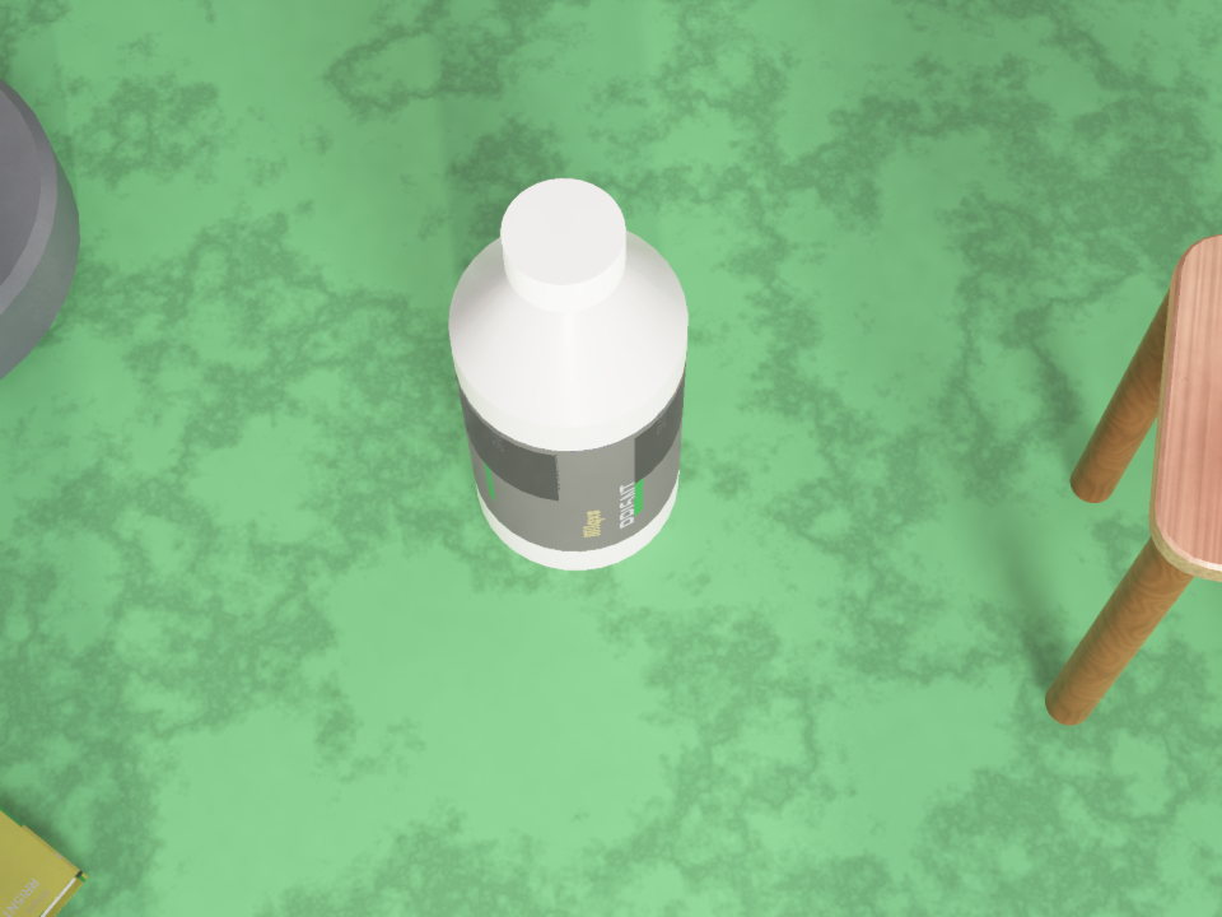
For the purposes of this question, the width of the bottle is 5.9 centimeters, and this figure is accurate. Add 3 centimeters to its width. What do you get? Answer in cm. 8.9 centimeters
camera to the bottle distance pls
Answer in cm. 46.5 centimeters
